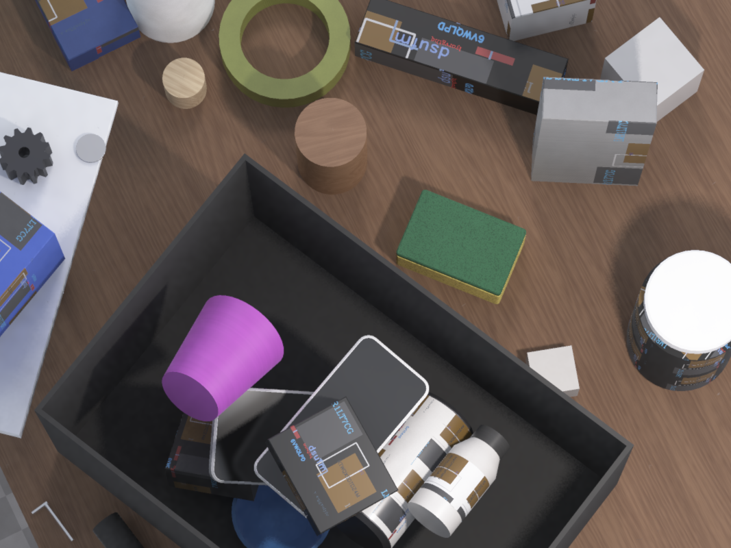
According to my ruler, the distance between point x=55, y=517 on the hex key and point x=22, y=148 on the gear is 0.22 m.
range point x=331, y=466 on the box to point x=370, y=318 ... 0.15 m
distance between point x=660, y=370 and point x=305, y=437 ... 0.22 m
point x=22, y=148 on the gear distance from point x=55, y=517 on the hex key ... 0.22 m
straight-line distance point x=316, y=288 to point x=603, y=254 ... 0.17 m
